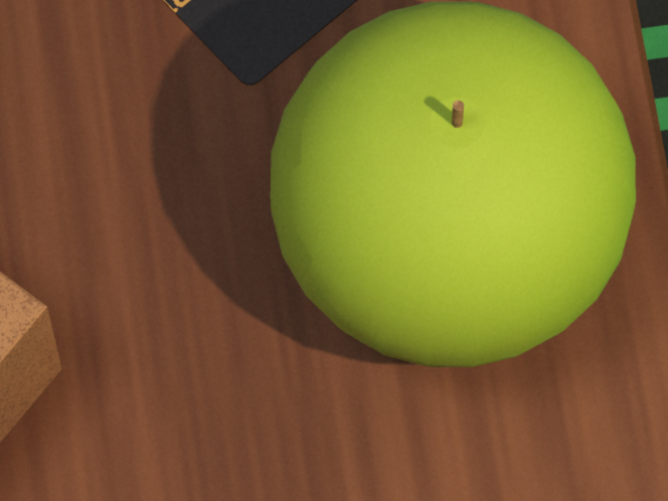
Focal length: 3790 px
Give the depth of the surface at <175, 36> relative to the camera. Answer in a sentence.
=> Measured from the camera, the surface at <175, 36> is 92.8 cm away.
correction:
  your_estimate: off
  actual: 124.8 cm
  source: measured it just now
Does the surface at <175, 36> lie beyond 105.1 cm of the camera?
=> Yes
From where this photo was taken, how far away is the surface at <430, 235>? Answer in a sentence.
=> The surface at <430, 235> sits 112.2 cm from the camera.
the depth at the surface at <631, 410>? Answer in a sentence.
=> Relative to the camera, the surface at <631, 410> sits at a depth of 120.4 cm.
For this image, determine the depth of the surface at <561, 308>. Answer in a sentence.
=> The scene depth at the surface at <561, 308> is 114.8 cm.
